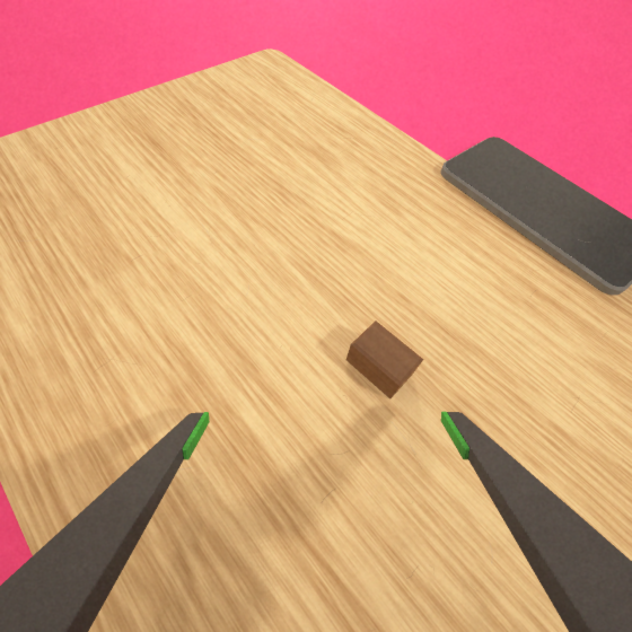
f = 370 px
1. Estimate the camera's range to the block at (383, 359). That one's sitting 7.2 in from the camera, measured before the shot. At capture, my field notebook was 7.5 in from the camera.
7.2 in
